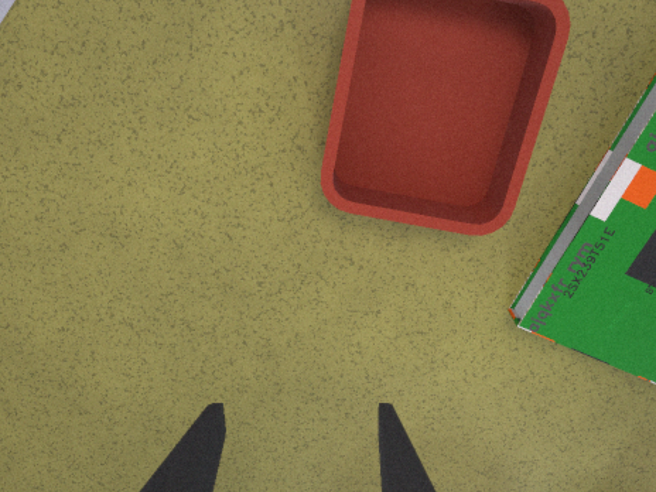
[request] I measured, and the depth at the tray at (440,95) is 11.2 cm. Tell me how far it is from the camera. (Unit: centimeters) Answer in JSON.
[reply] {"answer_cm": 11.2}
